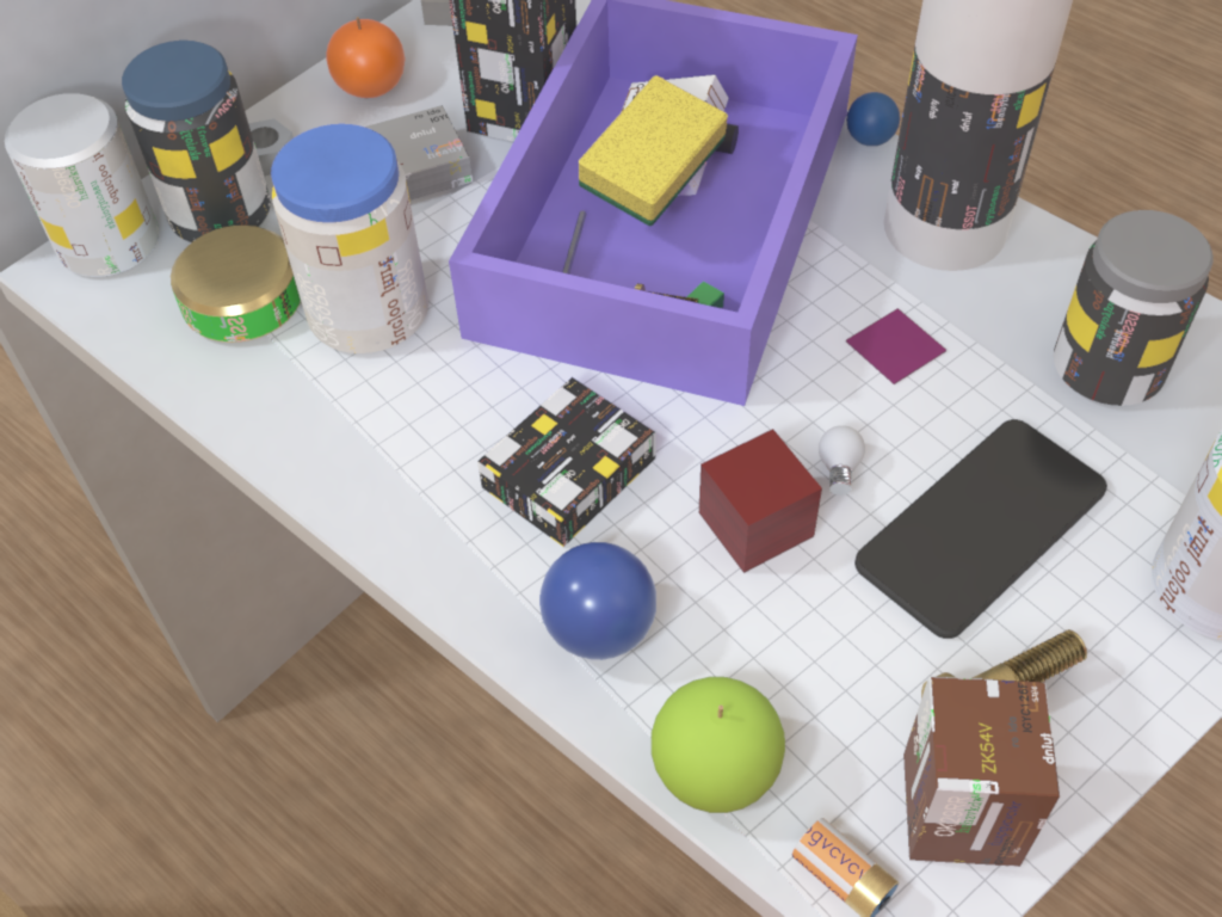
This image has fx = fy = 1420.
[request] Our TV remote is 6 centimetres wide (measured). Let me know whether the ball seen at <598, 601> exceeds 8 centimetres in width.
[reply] no
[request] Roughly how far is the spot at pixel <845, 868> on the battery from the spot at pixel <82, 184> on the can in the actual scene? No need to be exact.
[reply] 65 centimetres
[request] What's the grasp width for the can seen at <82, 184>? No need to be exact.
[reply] 7 centimetres
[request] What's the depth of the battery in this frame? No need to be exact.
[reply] 72 centimetres
